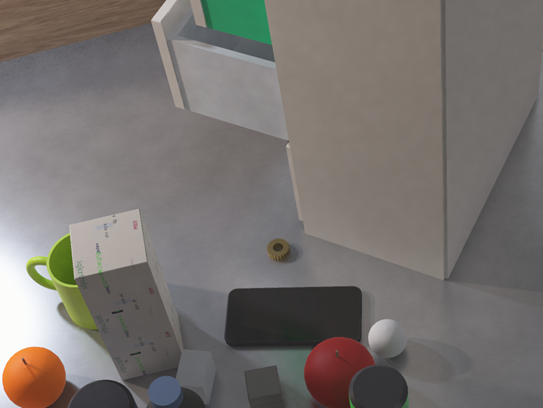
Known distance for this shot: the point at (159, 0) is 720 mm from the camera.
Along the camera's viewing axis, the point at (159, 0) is 720 mm out.
